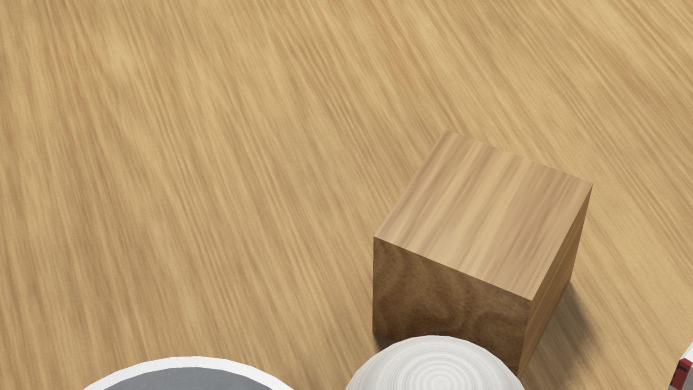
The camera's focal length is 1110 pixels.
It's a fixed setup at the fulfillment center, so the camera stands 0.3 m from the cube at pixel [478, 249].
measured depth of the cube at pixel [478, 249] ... 0.3 m.
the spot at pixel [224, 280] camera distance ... 0.35 m.
